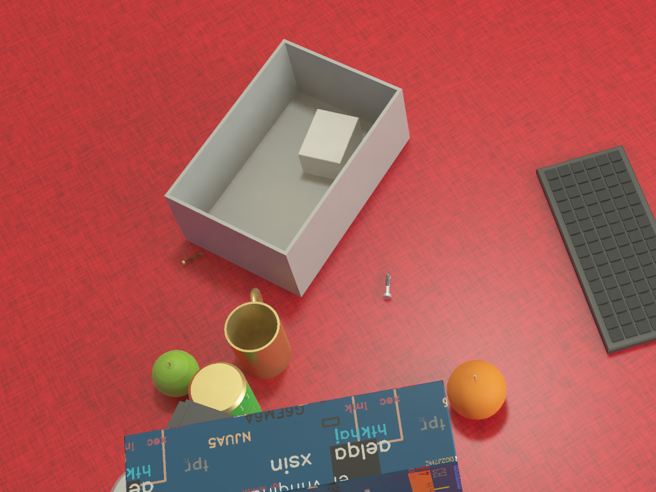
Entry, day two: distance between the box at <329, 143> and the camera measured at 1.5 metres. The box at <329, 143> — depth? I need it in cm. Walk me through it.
Depth = 150.0 cm (your figure)
So the depth is 150.0 cm.
